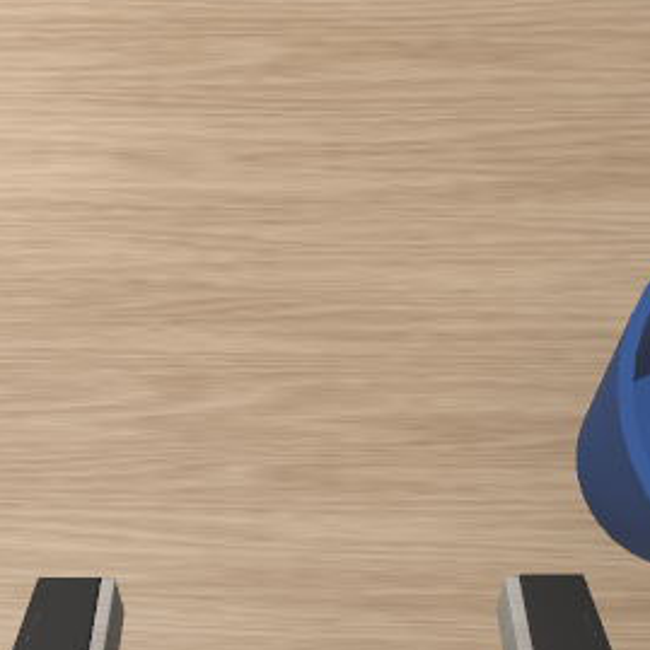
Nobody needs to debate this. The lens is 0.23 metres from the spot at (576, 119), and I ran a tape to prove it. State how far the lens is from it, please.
0.23 metres
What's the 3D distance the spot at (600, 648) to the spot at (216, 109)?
about 0.168 metres
